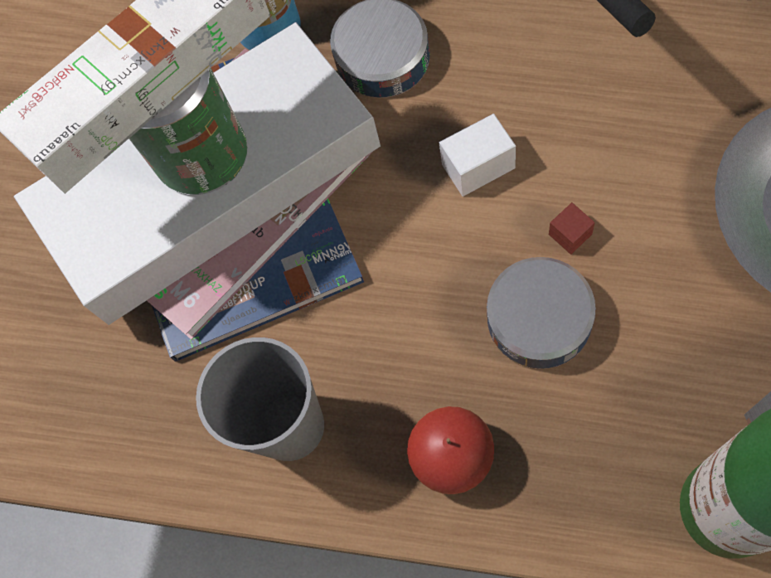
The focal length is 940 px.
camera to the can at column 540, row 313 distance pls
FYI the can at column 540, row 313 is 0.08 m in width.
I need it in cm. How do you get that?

Real size = 8.0 cm (your figure)
Endpoints: (487, 313), (594, 313)
Size in the image = 594 − 487 = 107 px
Depth = focal length × real size ÷ size in the image = 940 × 8.0 ÷ 107 = 70.3 cm
